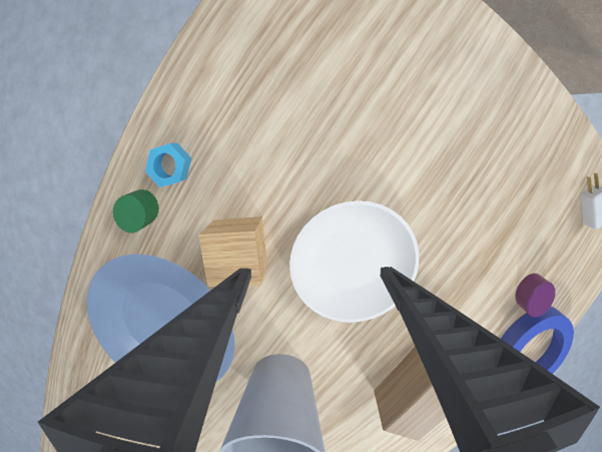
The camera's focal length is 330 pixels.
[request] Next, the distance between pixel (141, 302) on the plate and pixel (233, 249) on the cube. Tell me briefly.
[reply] They're about 0.136 m apart.
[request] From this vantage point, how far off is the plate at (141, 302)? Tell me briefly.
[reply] Roughly 0.292 m.
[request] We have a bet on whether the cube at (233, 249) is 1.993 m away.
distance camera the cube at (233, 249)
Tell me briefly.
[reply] 0.234 m from the camera.
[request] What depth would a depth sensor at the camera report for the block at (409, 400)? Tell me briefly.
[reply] Maybe 0.261 m.
